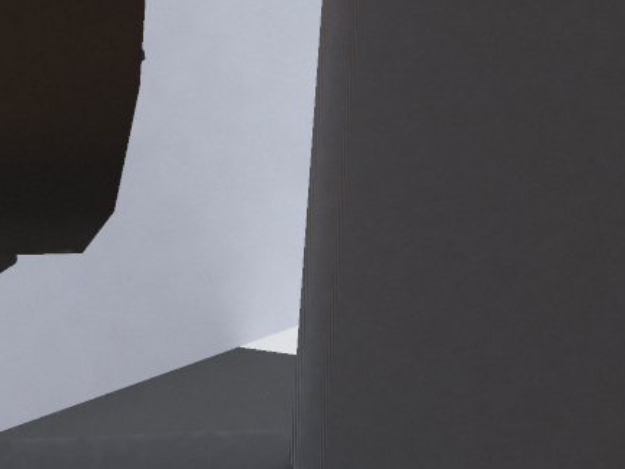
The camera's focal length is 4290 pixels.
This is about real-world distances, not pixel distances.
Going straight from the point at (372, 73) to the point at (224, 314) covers 188.1 in.
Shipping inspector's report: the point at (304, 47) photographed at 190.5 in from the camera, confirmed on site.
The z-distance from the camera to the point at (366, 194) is 8.9 in.
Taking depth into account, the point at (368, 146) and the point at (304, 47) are 181.8 in apart.
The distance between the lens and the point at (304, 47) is 190.5 in.
